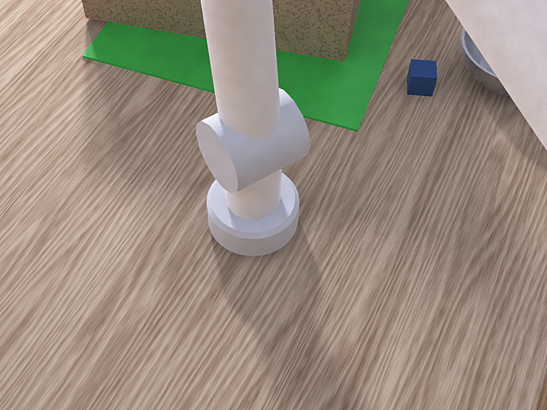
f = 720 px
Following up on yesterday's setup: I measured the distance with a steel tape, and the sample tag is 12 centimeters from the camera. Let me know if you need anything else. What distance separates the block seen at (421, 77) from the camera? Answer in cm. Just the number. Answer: 74.3
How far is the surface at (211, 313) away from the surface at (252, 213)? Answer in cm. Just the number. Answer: 9.1
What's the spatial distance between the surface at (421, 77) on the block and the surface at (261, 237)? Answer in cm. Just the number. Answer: 26
